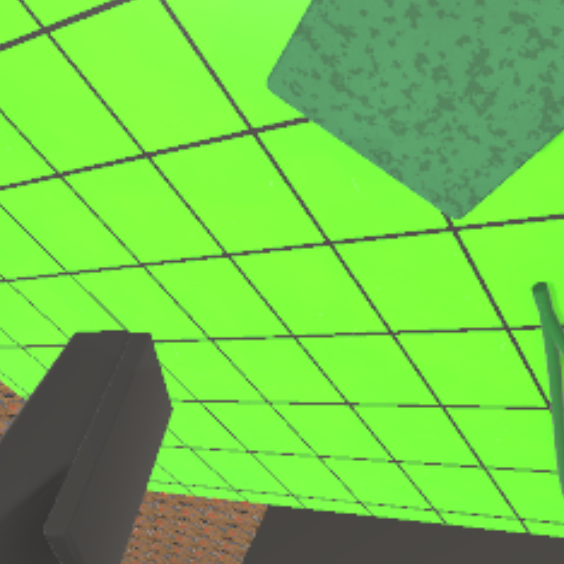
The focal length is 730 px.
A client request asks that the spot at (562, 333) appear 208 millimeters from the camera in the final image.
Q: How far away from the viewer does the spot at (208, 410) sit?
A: ~489 millimeters
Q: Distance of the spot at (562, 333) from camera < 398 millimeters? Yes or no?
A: Yes
